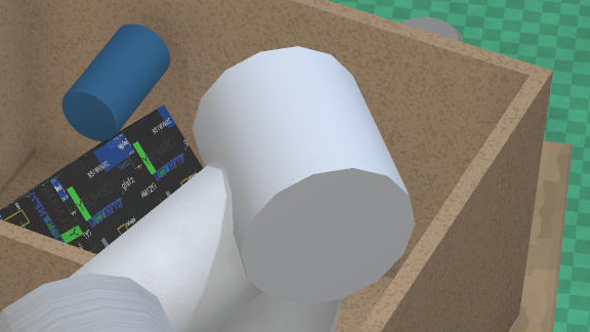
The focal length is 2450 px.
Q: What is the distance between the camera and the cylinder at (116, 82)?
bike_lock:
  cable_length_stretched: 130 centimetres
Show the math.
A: Actual size: about 8.7 cm
Edge pixels: (78, 130), (155, 33)
Size in the image = sqrt((155 - 78)^2 + (130 - 33)^2) = 124 px
Distance = focal length * actual size / size in the image = 2450 * 8.7 / 124 = 171.9 cm
